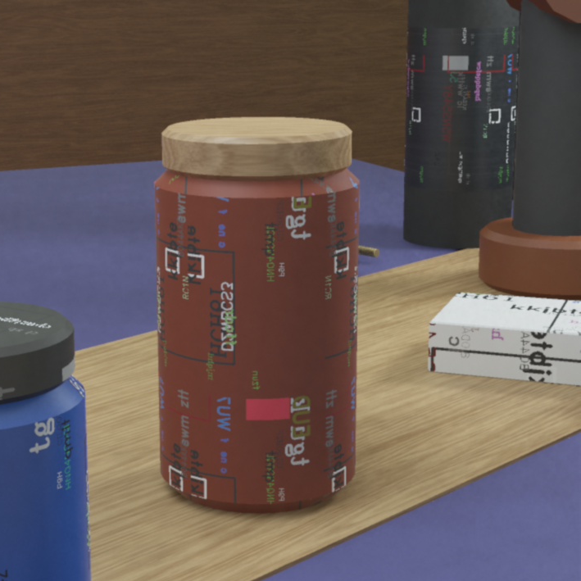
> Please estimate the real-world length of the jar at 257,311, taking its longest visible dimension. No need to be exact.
Approx. 0.15 metres
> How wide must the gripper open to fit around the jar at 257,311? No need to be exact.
Approx. 0.07 metres
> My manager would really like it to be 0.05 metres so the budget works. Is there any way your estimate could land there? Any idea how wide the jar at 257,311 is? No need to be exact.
Approx. 0.07 metres
